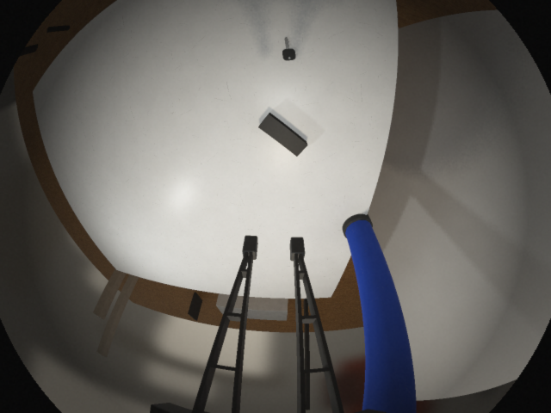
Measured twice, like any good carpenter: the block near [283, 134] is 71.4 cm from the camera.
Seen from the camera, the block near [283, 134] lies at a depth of 71.4 cm.
